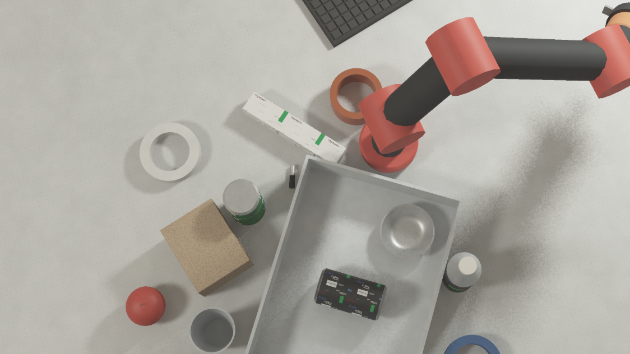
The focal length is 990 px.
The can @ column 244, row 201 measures 6 cm across.
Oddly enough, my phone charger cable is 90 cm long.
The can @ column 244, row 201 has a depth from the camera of 176 cm.
